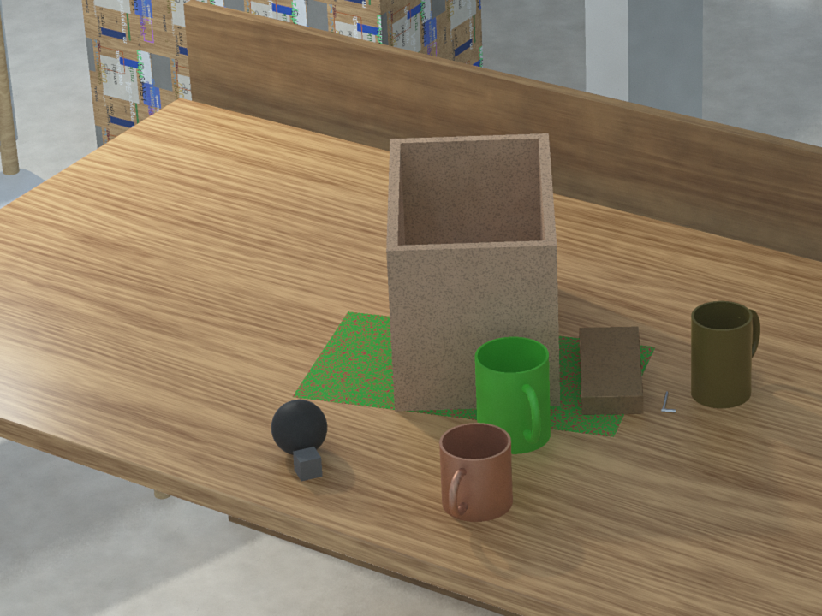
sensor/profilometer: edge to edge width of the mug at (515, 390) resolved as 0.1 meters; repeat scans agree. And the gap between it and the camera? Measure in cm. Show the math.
Real size = 10.0 cm (given)
Endpoints: (476, 397), (549, 394)
Size in pixels = √((549 − 476)² + (397 − 394)²) = 73 px
Focal length ≈ 2930 px
Distance from the camera = focal length × real size / size in pixels = 2930 × 10.0 / 73 = 401.4 cm
